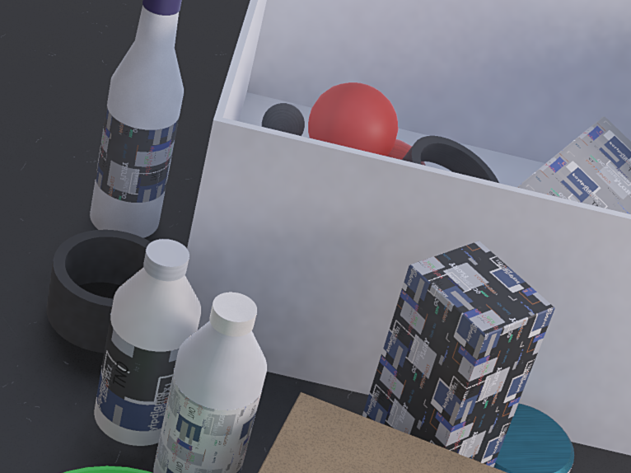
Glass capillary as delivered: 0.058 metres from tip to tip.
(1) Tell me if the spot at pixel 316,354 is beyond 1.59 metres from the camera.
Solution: No
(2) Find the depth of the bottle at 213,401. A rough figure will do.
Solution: Roughly 1.05 metres
